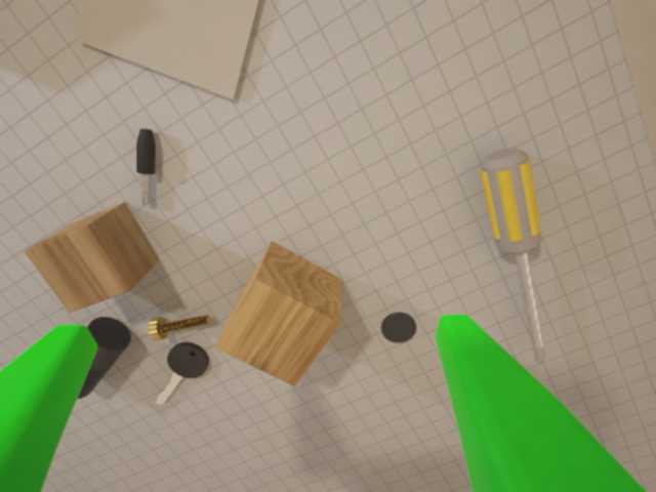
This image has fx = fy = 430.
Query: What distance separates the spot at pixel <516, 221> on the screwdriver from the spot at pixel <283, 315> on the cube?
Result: 12.3 centimeters.
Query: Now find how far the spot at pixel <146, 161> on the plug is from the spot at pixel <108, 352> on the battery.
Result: 11.5 centimeters.
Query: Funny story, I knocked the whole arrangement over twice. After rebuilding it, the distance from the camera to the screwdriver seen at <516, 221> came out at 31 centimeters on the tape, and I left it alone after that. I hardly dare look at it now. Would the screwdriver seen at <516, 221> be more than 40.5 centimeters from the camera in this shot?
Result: No.
